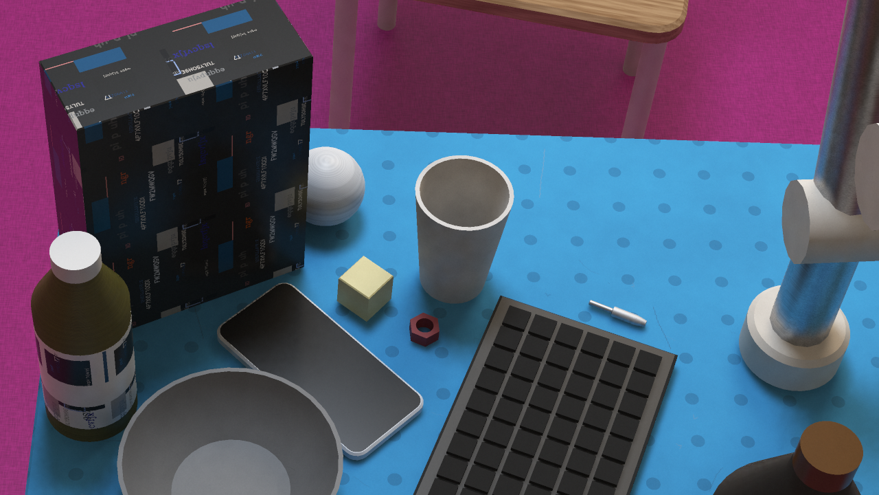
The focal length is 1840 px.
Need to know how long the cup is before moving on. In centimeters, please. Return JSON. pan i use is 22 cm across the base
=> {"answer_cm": 11}
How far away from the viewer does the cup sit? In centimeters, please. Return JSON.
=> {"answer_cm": 129}
